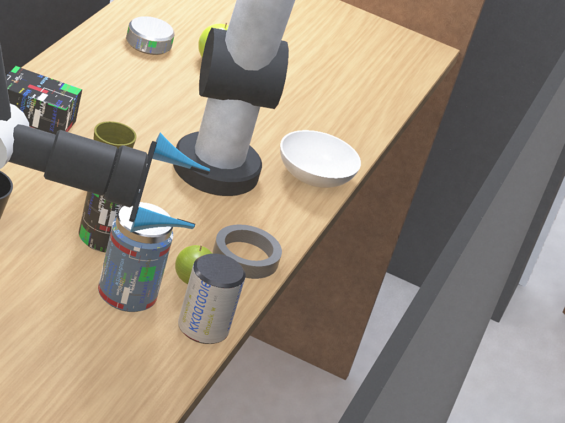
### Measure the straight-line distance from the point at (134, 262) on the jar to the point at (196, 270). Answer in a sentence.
Between the point at (134, 262) on the jar and the point at (196, 270), the distance is 0.09 metres.

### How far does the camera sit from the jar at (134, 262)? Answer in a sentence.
The camera is separated from the jar at (134, 262) by 2.08 metres.

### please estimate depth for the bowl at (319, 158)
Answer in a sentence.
The z-distance from the camera to the bowl at (319, 158) is 2.58 metres.

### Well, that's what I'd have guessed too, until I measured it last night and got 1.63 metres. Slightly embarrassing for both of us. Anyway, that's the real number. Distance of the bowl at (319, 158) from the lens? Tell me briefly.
The depth of the bowl at (319, 158) is 1.63 metres.

